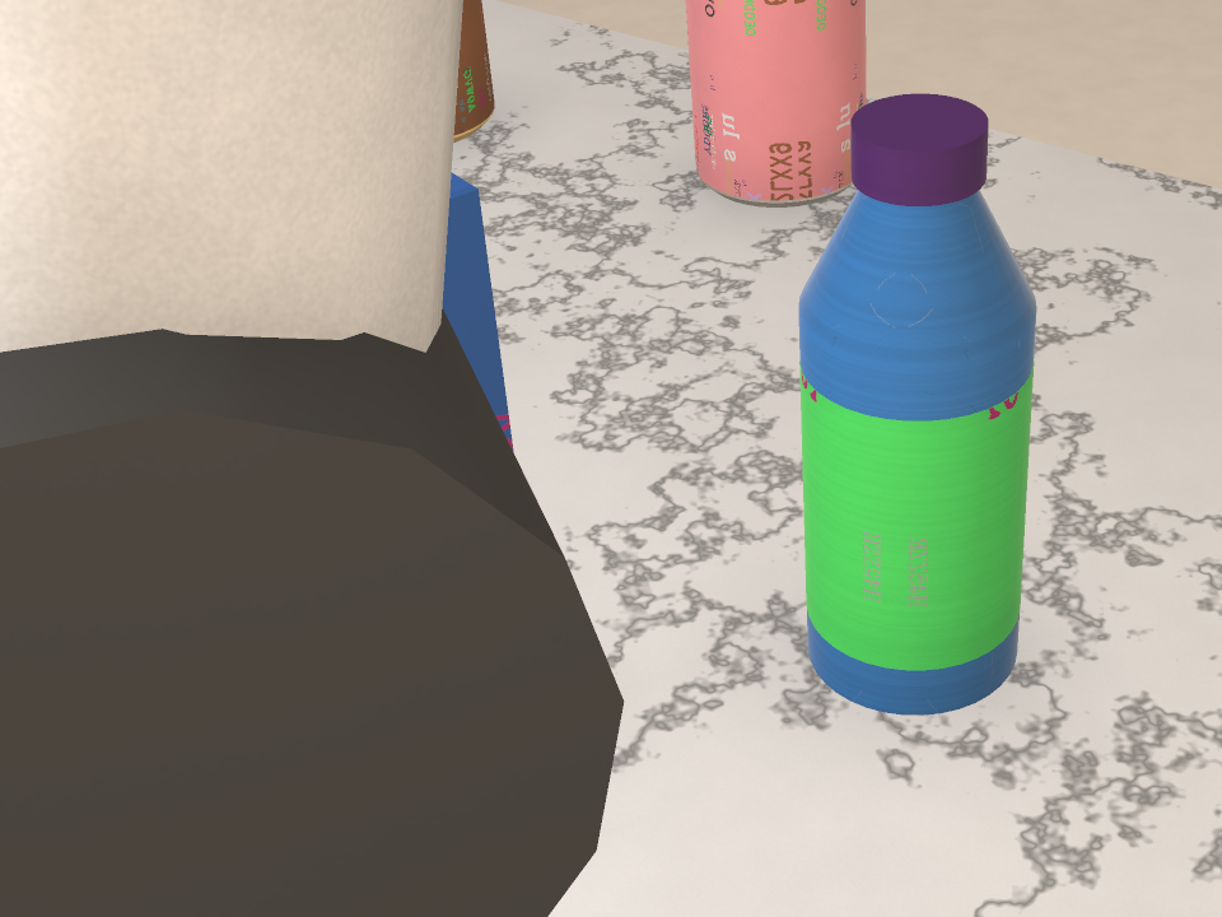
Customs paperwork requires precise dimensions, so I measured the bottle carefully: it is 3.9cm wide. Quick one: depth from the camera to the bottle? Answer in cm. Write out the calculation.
Real size: about 3.9 cm (as stated)
Edges: (801, 405), (1030, 405)
Apparent size = 1030 - 801 = 229 px
Focal length: about 1860 px
Distance from the camera = focal length * real size / apparent size = 1860 * 3.9 / 229 = 31.7 cm
